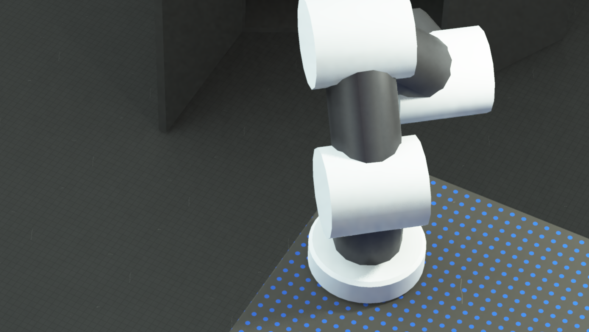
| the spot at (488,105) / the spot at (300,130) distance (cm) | 117 |
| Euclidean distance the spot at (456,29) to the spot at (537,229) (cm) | 24 |
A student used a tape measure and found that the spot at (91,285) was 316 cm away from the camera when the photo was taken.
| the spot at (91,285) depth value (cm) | 316 |
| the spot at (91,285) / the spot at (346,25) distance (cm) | 116 |
